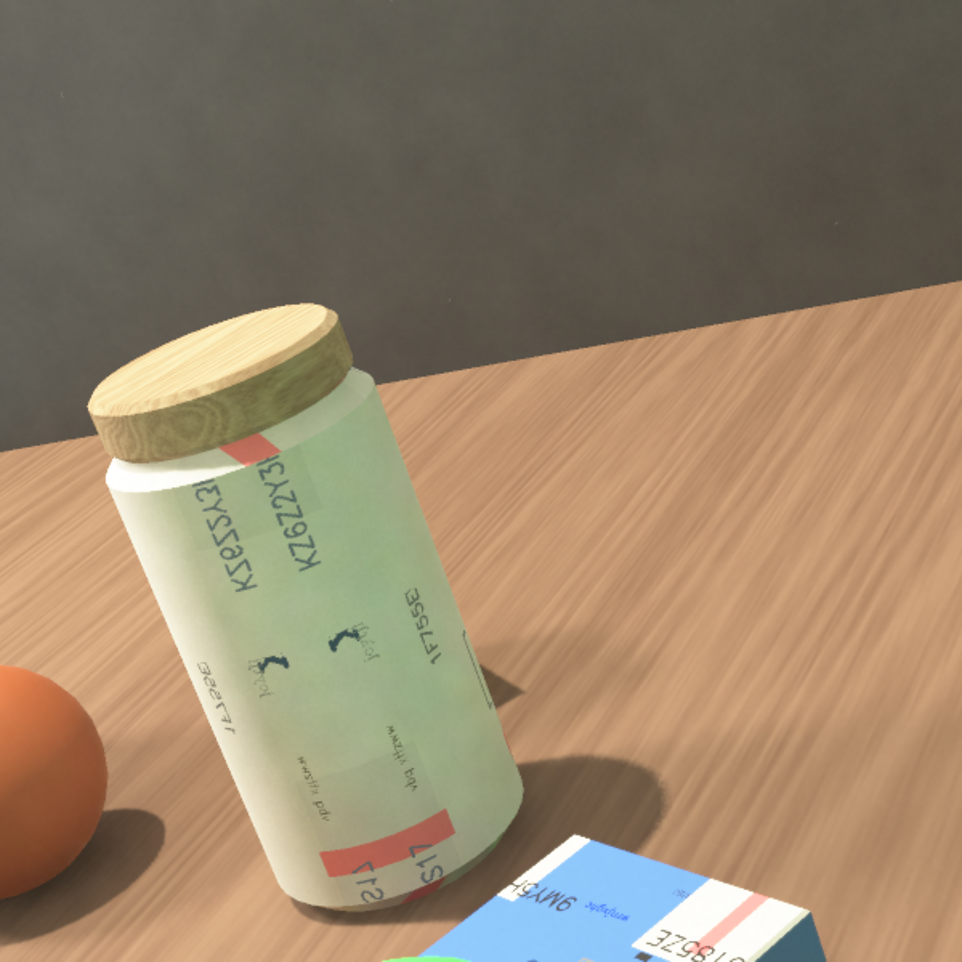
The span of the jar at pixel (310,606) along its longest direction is 150 mm.
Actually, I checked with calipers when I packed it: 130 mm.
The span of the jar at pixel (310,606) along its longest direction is 130 mm.
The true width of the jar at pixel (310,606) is 58 mm.
